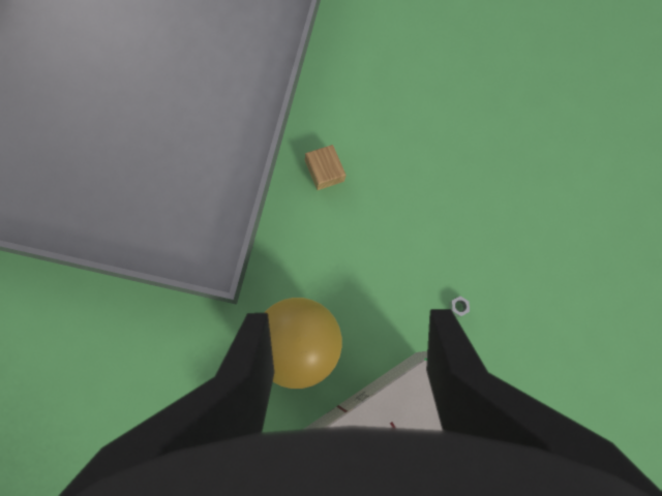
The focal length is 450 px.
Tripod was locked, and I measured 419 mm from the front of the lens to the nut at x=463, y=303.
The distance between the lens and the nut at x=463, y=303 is 419 mm.
